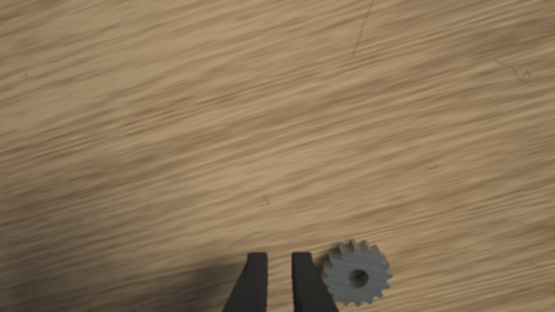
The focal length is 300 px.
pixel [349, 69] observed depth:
107 millimeters.
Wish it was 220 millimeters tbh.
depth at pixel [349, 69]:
107 millimeters.
